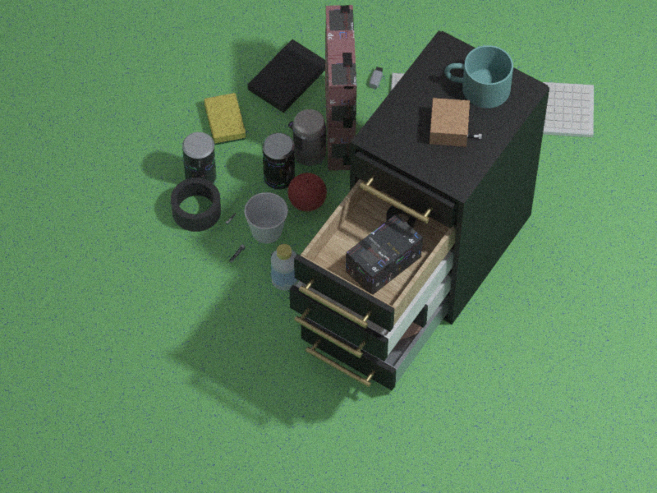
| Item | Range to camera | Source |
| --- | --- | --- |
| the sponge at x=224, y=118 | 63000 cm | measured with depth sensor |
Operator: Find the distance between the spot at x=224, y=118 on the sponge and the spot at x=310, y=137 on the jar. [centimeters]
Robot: It's about 22 cm.
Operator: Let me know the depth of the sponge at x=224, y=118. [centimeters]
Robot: It looks closer to 480 cm, so I'd double-check that 63000 cm.
